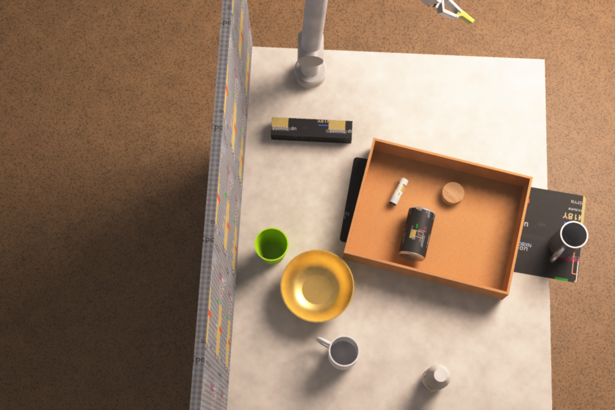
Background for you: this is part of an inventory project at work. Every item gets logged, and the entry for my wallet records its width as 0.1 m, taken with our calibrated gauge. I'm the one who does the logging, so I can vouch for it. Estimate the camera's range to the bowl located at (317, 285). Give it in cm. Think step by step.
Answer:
True size ≈ 17.5 cm
Endpoints: (280, 286), (353, 286)
Size in pixels = 353 - 280 = 73 px
Focal length ≈ 920 px
Distance from the camera = focal length × true size / size in pixels = 920 × 17.5 / 73 = 220.5 cm
